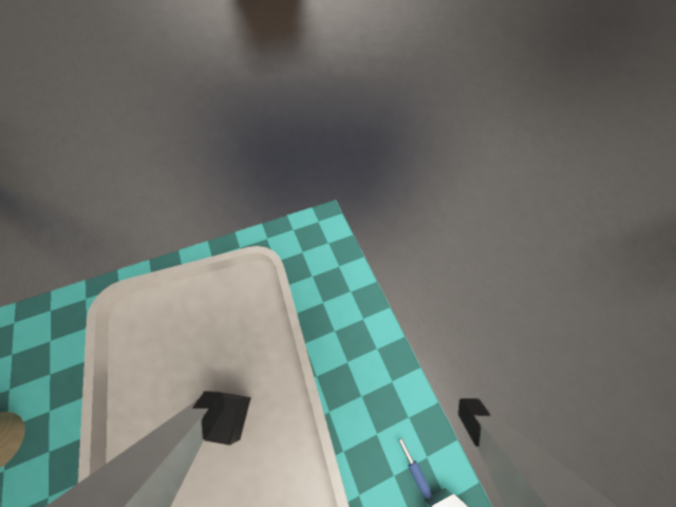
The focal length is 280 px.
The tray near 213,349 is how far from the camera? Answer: 253 millimetres
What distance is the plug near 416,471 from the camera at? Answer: 215 millimetres
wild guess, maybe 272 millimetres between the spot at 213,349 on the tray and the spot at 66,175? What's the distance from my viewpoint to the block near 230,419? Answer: 204 millimetres
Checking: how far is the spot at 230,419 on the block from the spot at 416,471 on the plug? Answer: 145 millimetres
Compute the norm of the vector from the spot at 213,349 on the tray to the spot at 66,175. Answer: 1488 millimetres
